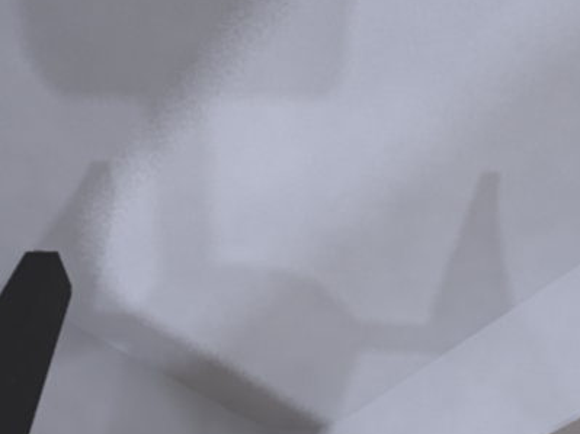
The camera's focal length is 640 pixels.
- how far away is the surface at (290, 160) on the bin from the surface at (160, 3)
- About 61mm.
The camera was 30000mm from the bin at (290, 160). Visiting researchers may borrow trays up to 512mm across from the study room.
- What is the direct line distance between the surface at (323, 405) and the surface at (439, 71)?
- Looks like 156mm.
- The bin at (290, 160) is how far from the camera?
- 30000mm can't be right. It looks like about 206mm.
